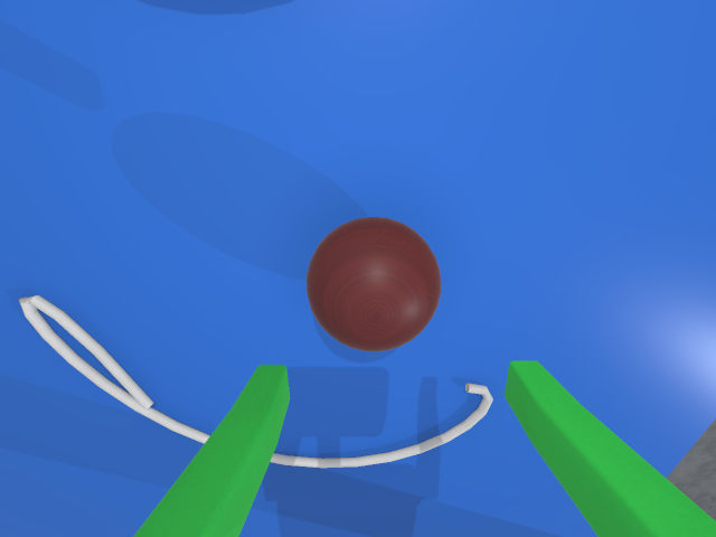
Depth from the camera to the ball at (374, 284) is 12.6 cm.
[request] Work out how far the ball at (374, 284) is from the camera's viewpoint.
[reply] That's 12.6 cm.
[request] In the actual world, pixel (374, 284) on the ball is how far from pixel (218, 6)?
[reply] It comes to 13.6 cm.
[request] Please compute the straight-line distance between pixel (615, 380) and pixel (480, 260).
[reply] Straight line: 12.8 cm.
